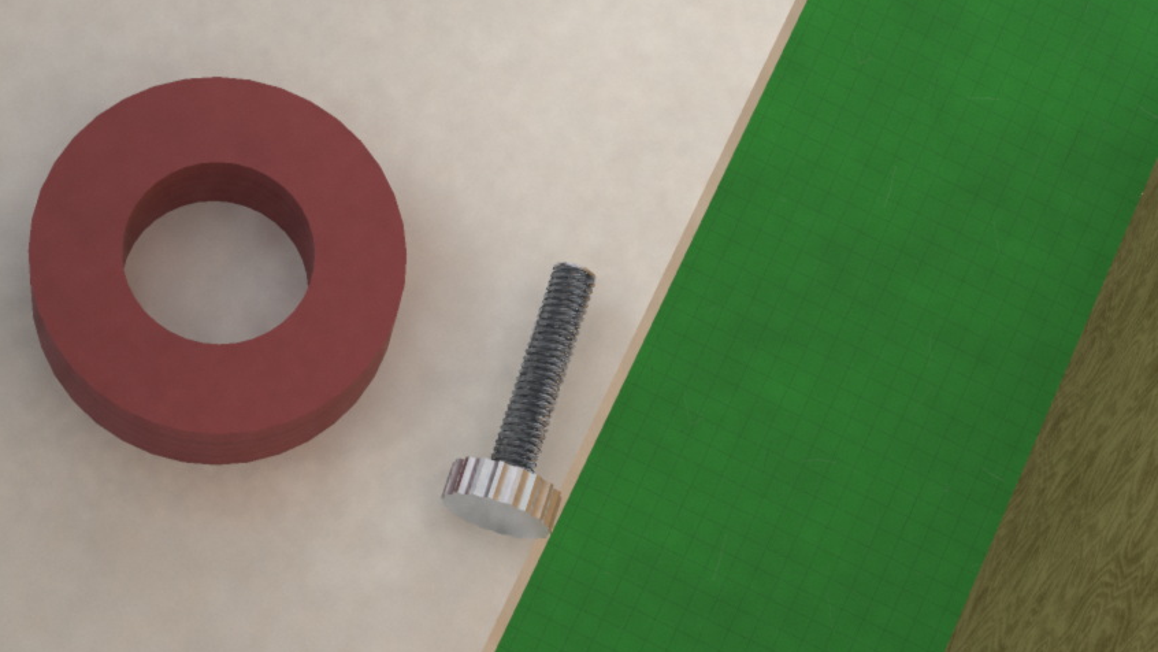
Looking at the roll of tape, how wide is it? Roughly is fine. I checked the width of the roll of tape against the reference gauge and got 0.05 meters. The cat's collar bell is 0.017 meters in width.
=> 0.05 meters
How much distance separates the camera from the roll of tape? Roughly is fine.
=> 0.44 meters
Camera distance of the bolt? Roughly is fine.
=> 0.43 meters
